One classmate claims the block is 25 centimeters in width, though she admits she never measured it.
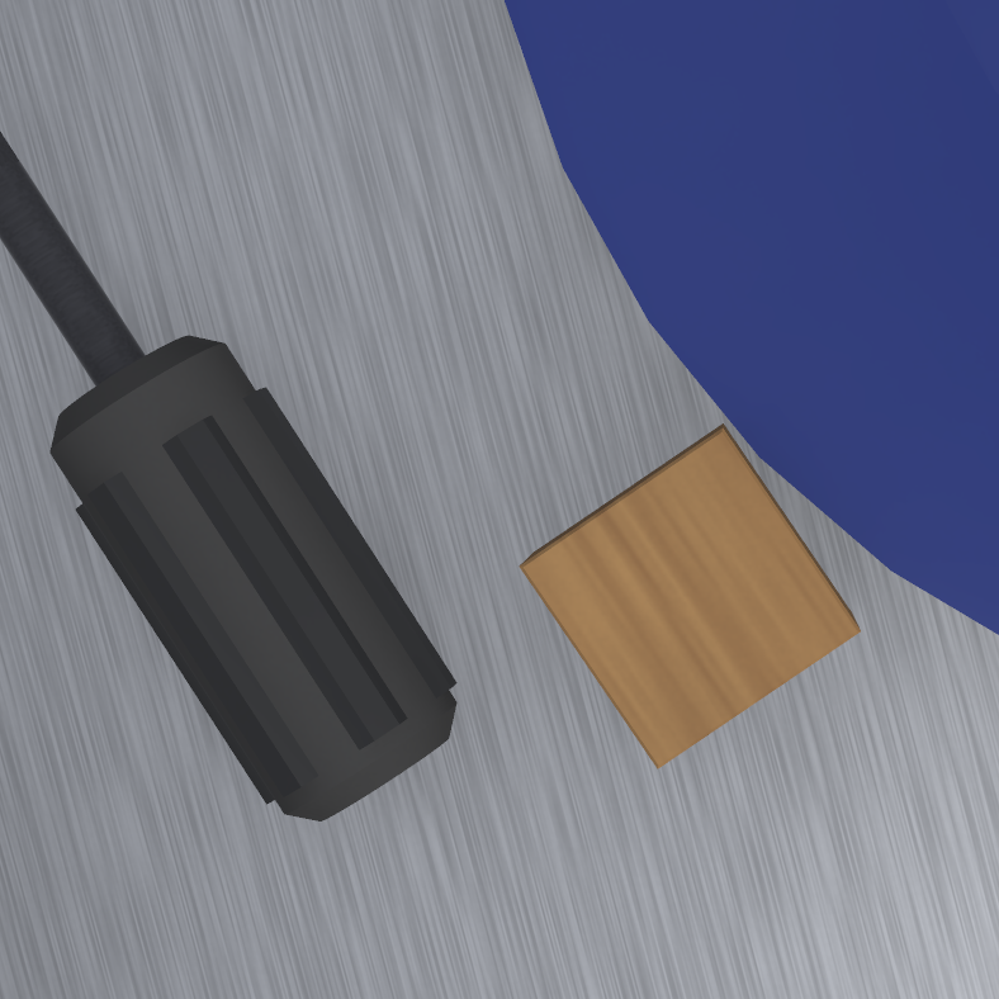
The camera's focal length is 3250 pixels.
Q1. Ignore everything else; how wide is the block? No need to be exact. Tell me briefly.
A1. Maybe 3 centimeters.

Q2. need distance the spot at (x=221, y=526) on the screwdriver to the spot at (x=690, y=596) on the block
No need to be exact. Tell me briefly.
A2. I'd say 5 centimeters.

